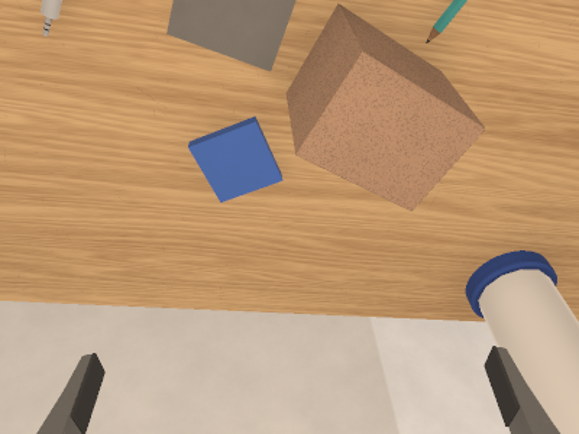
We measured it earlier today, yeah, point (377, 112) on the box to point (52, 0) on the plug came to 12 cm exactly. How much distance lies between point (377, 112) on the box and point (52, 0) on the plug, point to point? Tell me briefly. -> Straight line: 12 cm.
